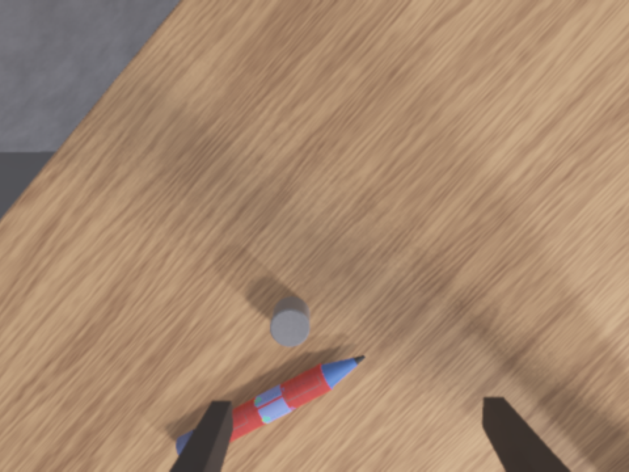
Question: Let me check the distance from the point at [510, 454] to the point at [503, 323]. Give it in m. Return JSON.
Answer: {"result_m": 0.19}

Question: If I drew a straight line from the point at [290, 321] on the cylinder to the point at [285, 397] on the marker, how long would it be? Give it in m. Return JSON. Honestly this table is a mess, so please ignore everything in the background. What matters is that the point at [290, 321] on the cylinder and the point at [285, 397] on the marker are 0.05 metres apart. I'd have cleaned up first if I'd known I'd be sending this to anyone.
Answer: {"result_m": 0.05}

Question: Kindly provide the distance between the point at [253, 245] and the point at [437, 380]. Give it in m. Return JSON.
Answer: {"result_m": 0.14}

